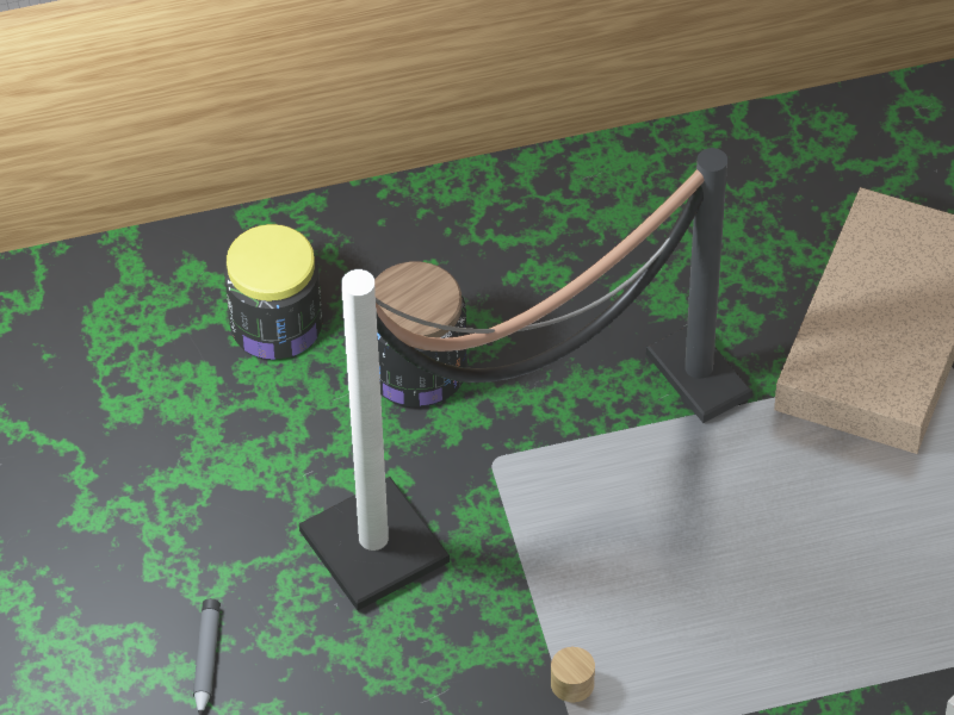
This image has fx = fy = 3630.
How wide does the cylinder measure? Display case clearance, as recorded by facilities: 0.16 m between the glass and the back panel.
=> ~0.04 m
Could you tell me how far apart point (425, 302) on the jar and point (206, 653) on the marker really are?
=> ~0.37 m
